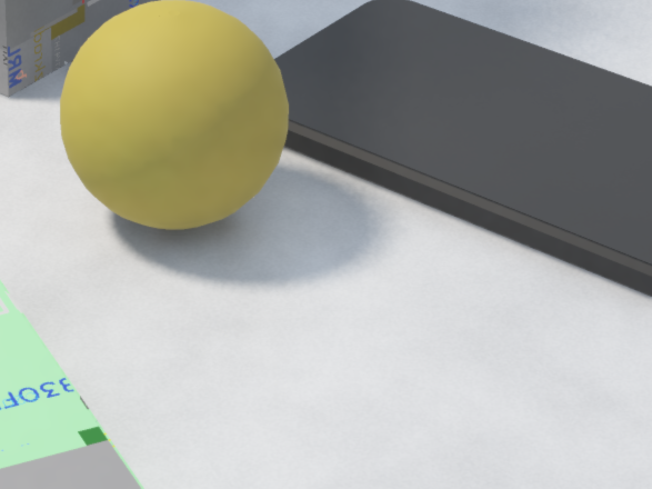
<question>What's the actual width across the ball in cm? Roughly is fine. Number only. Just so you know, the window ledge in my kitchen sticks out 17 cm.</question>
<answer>5</answer>
